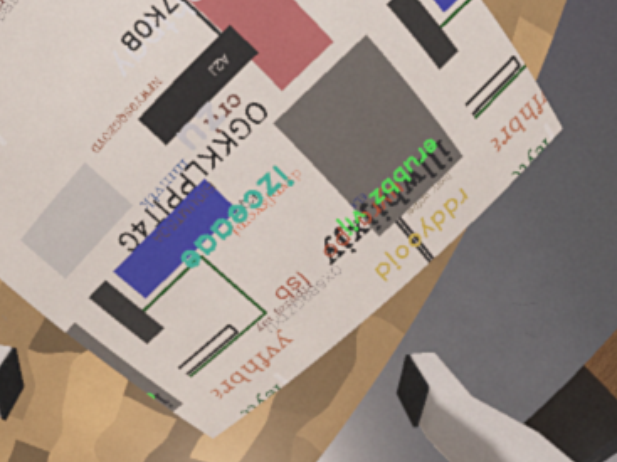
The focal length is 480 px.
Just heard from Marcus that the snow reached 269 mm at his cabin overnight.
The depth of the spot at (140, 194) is 164 mm.
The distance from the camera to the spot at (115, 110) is 152 mm.
